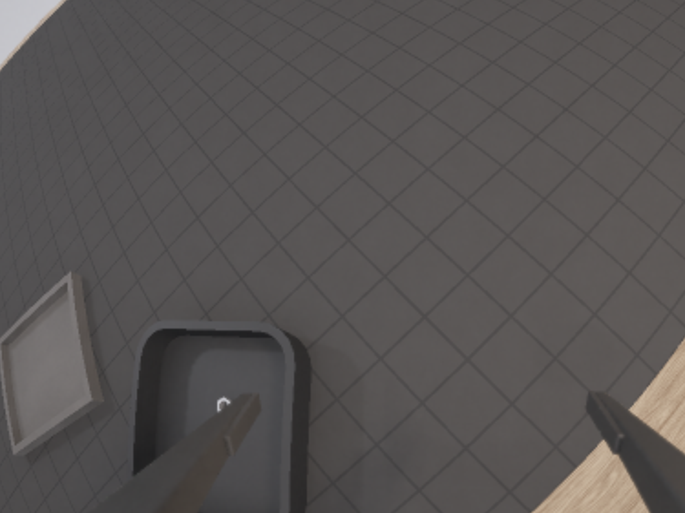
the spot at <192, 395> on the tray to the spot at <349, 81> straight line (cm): 25.3
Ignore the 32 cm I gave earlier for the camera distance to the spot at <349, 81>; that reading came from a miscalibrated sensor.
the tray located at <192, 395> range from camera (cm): 25.9
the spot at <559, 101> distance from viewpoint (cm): 26.1
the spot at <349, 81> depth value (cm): 31.8
